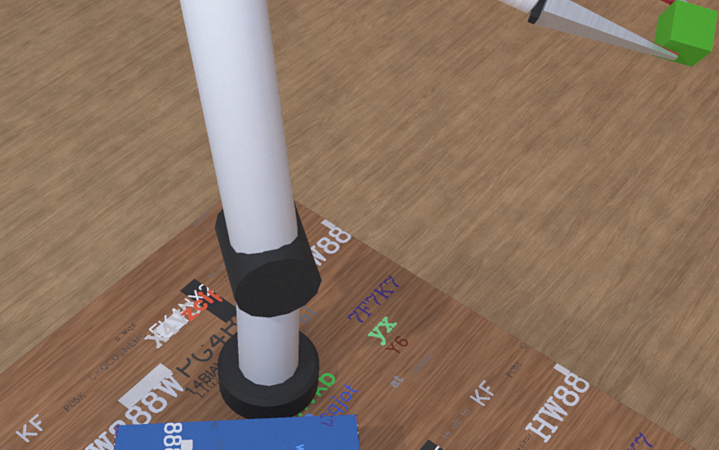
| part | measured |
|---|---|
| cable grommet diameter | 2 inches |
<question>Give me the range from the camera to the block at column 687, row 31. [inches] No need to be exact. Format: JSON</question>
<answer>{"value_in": 33}</answer>
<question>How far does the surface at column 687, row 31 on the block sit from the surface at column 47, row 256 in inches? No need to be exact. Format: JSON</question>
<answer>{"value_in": 56}</answer>
